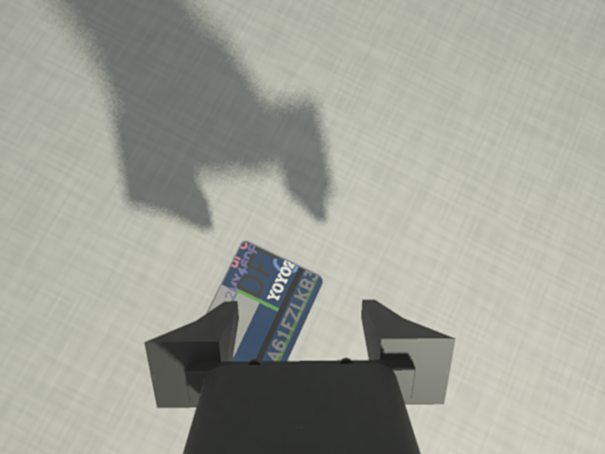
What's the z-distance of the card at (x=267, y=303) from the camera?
23.4 centimeters.
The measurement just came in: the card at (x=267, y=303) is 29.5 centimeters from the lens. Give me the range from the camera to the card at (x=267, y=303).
29.5 centimeters.
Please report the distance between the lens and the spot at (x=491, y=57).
33.5 centimeters.
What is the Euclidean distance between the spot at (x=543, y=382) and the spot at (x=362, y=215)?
18.5 centimeters.
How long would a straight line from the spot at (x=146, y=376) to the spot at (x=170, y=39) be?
26.2 centimeters.
